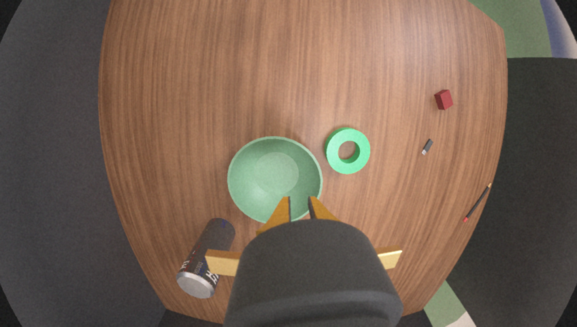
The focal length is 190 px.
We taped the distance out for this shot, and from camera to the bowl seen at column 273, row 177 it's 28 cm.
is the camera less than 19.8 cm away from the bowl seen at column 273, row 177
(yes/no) No.
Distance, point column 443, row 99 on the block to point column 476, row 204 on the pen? 28.9 cm.
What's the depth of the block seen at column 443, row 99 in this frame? 22.7 cm.
